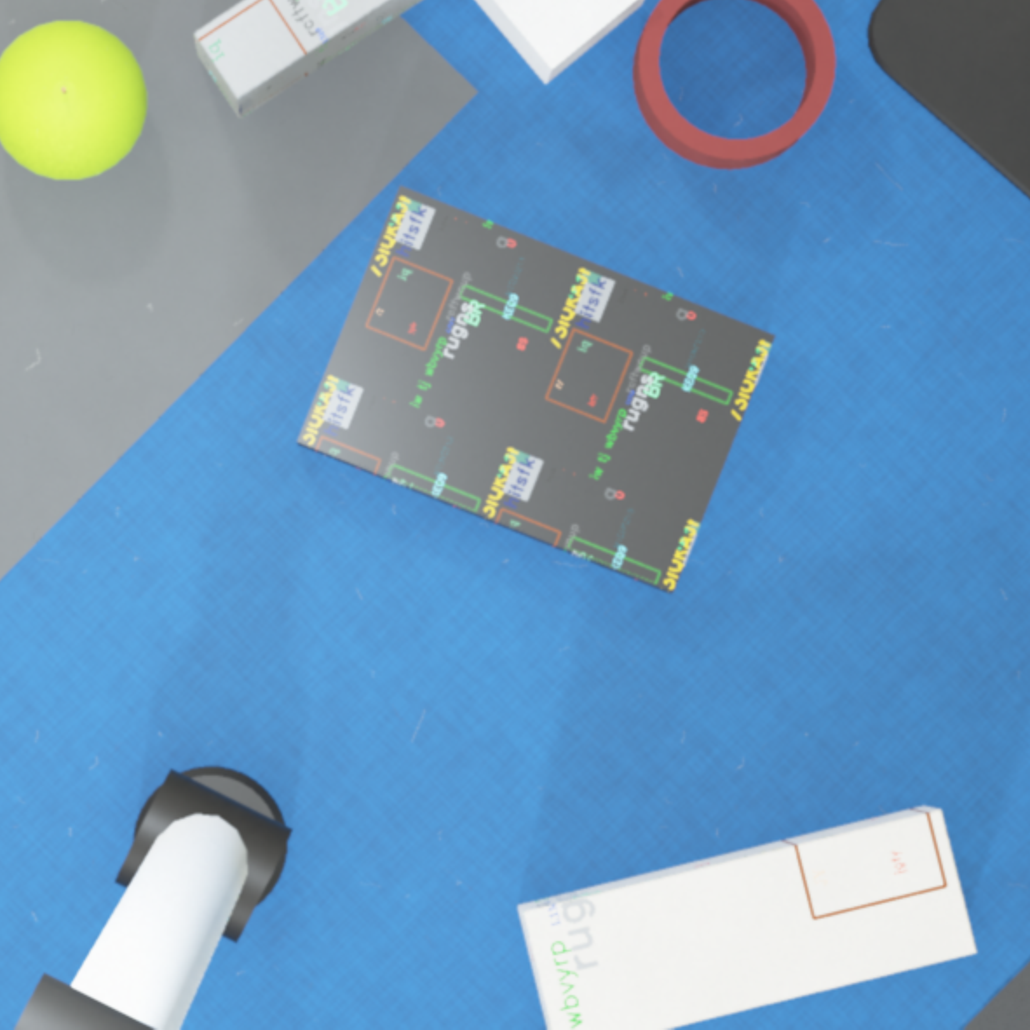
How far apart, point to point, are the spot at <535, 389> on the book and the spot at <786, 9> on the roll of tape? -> About 22 centimetres
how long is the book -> About 20 centimetres
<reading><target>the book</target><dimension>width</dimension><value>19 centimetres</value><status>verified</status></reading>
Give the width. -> 19 centimetres
